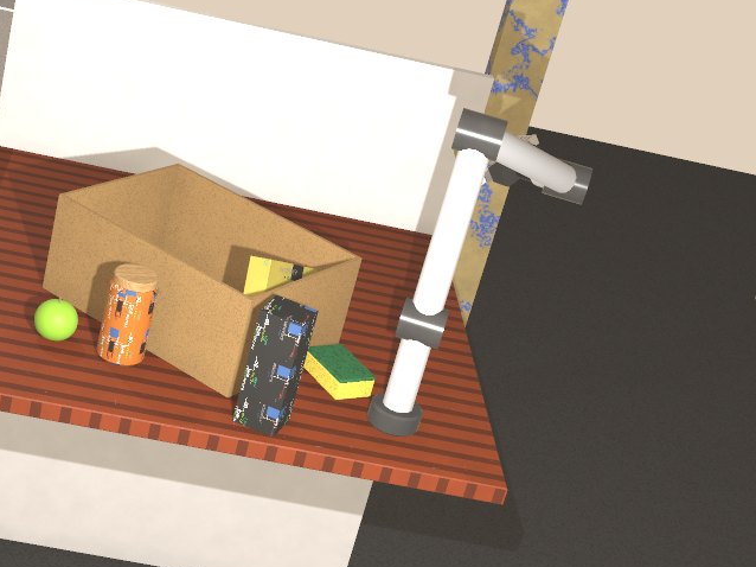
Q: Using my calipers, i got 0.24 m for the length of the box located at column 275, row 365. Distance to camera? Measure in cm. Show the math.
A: Actual span ≈ 24.0 cm (given)
Endpoints: (257, 430), (291, 300)
Span in the image = √((291 − 257)² + (430 − 300)²) = 134 px
Focal length ≈ 1580 px
Depth = focal length × actual span ÷ span in the image = 1580 × 24.0 ÷ 134 = 283.0 cm
